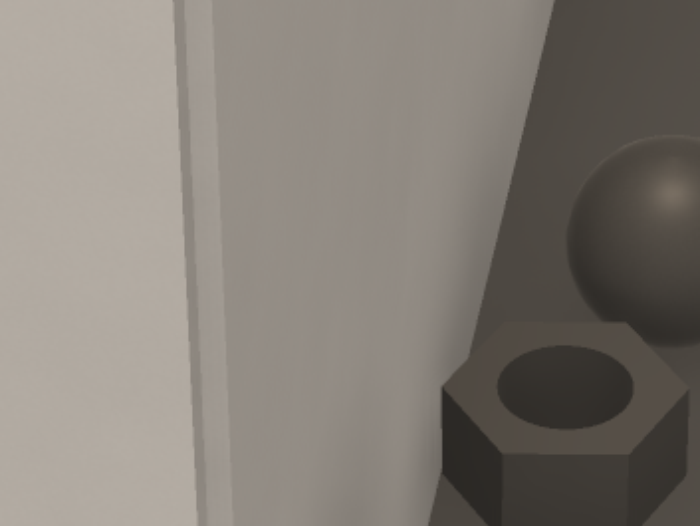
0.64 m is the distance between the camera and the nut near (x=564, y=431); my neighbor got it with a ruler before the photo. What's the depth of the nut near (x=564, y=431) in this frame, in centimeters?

Based on your figure, 64 cm.

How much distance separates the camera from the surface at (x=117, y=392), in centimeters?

That's 47.3 cm.

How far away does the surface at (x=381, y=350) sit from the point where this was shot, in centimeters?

That's 58.8 cm.

